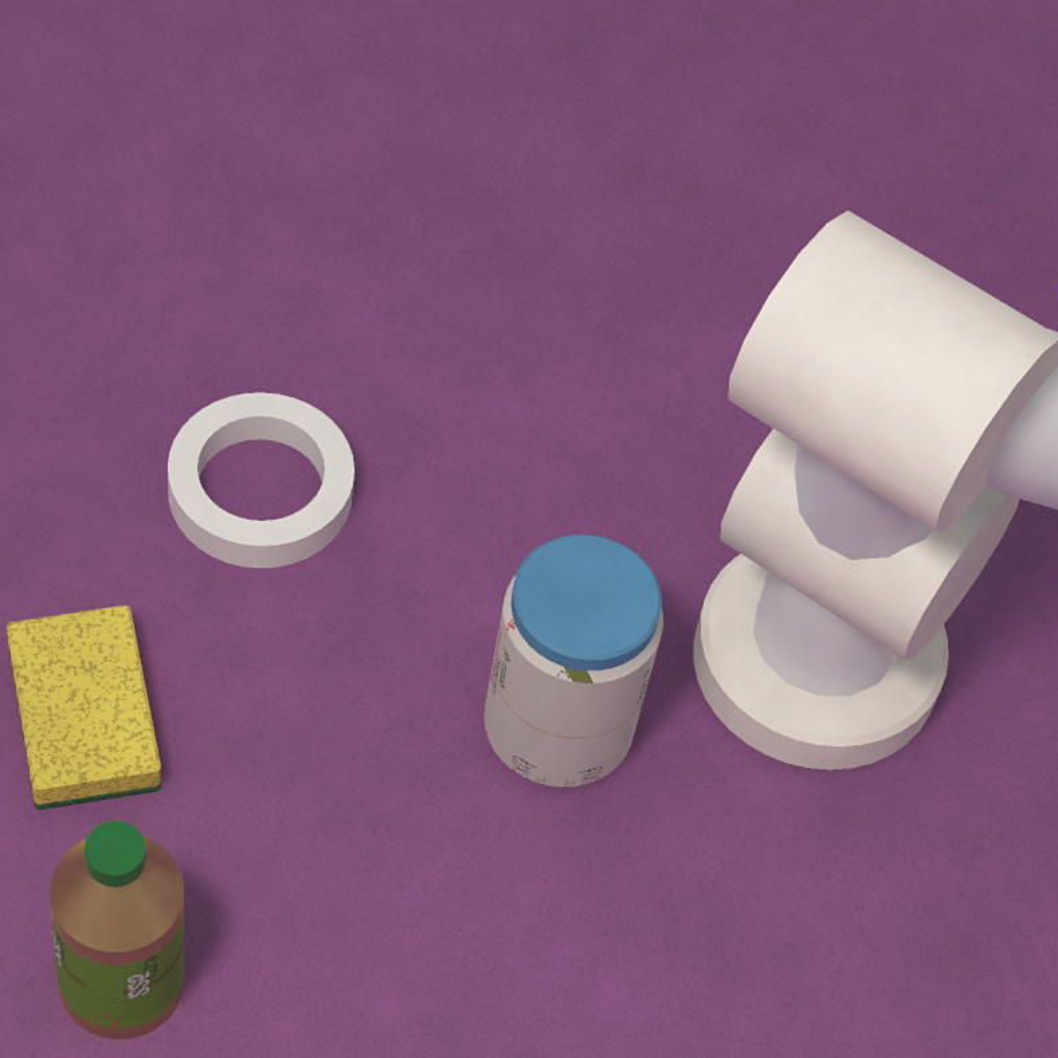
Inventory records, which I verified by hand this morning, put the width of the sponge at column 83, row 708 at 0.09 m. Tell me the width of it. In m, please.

0.09 m wide.

